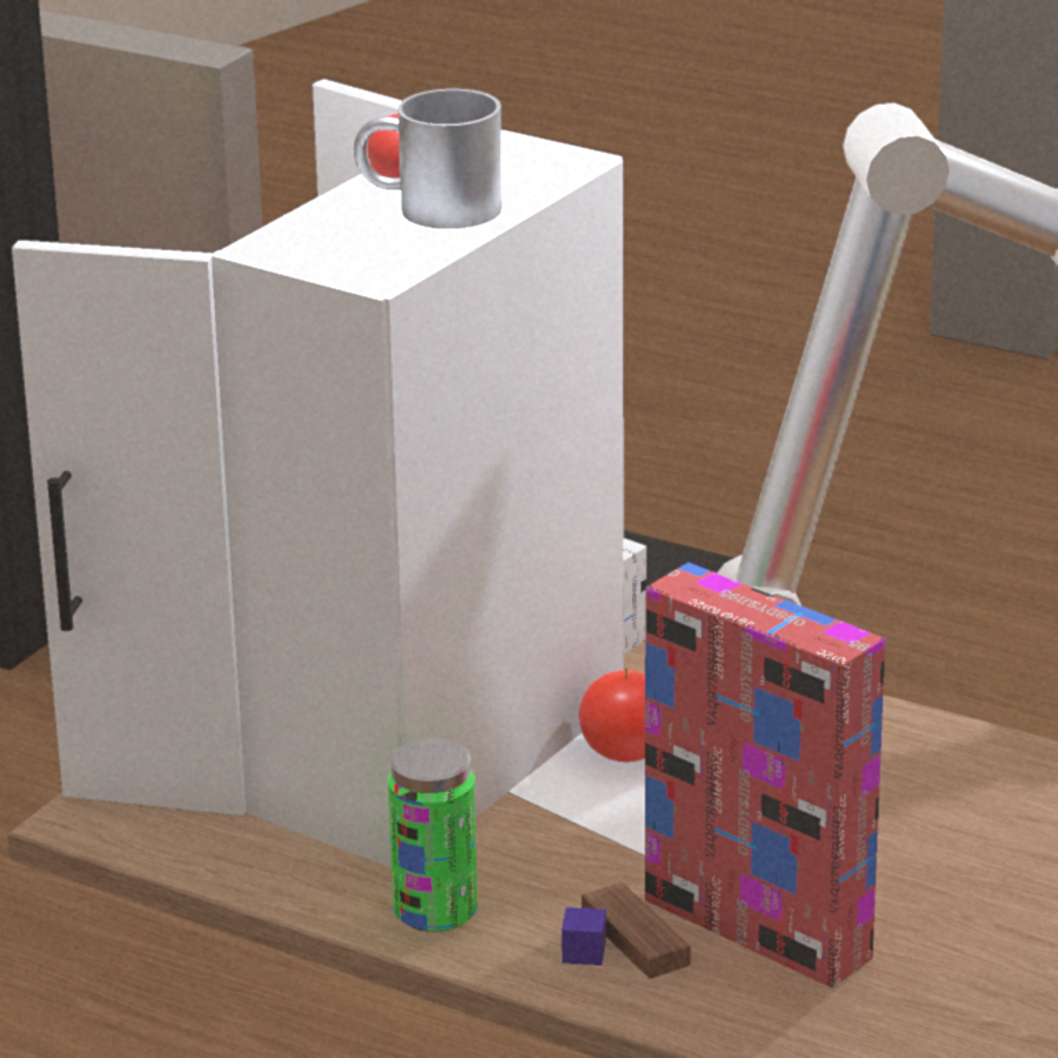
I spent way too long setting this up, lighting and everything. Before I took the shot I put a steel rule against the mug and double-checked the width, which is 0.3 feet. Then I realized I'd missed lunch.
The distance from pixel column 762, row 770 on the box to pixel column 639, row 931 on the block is 0.4 feet.
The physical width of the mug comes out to 0.3 feet.
